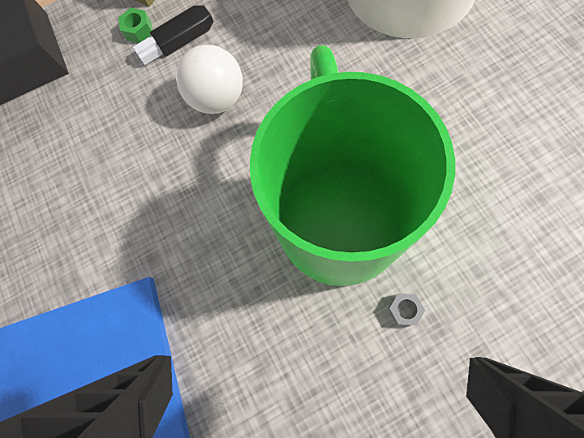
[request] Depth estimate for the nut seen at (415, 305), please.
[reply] Somewhere near 20.5 cm.
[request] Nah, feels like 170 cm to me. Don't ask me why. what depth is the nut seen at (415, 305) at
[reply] 20.5 cm or so.
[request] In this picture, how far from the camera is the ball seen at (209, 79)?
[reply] Around 21.9 cm.
